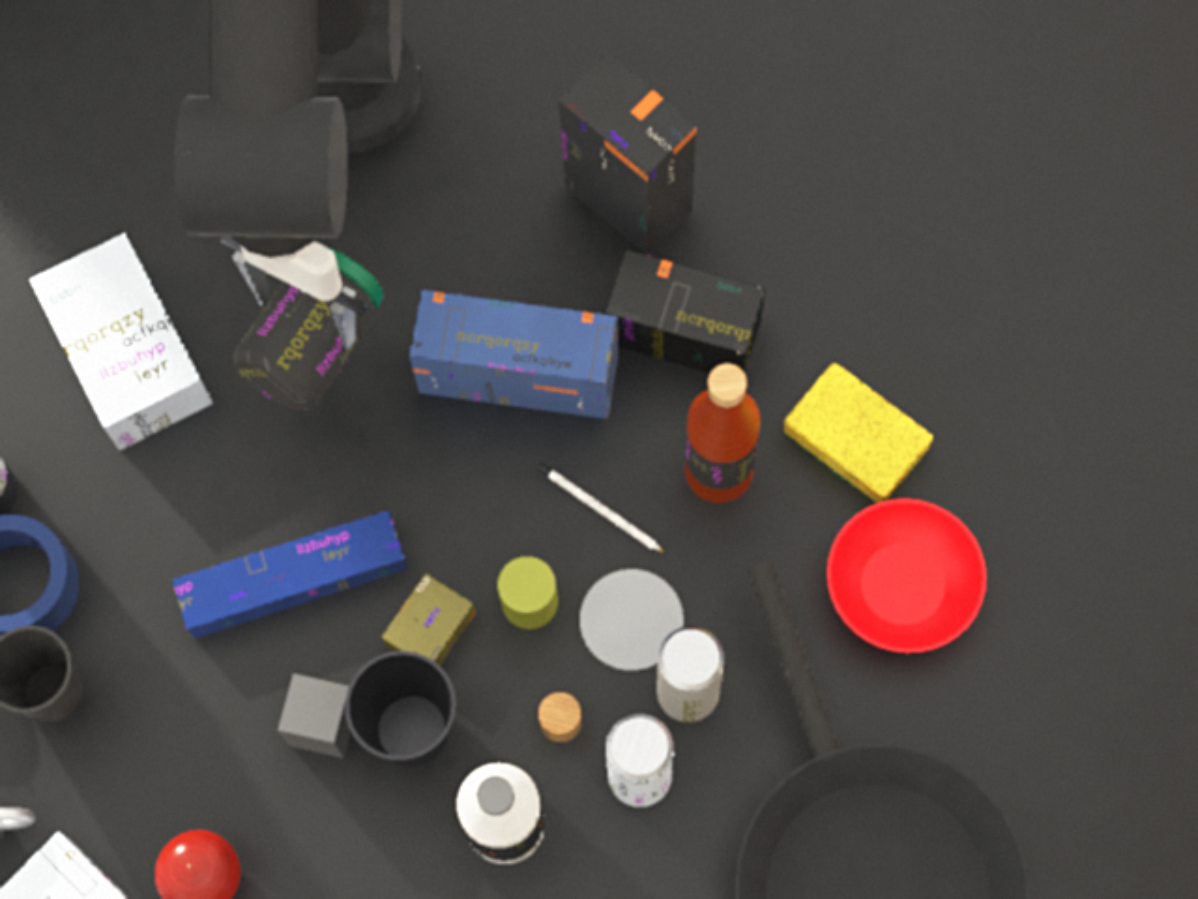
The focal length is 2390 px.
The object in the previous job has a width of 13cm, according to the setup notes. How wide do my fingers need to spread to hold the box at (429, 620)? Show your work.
Depth ~ 204.1 cm
Edge pixels: (403, 607), (455, 642)
Size in pixels = sqrt((455 - 403)**2 + (642 - 607)**2) = 63 px
True size = depth * size in pixels / focal length = 204.1 * 63 / 2390 = 5.4 cm
